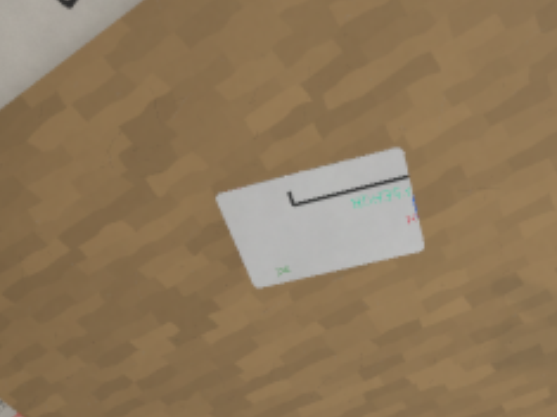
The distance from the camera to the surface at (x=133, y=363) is 0.32 m.
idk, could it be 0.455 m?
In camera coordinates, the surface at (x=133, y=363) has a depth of 0.32 m.
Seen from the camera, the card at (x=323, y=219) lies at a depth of 0.266 m.
